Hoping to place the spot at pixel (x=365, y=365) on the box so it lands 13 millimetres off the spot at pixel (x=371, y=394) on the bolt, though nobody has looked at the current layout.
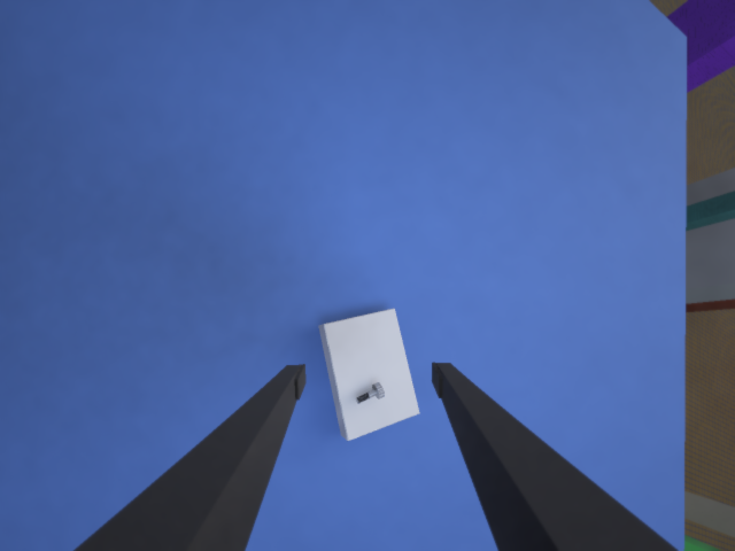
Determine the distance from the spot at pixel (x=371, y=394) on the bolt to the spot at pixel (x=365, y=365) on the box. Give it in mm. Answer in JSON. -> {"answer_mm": 23}
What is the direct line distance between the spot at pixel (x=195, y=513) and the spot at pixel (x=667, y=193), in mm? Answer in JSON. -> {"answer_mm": 712}
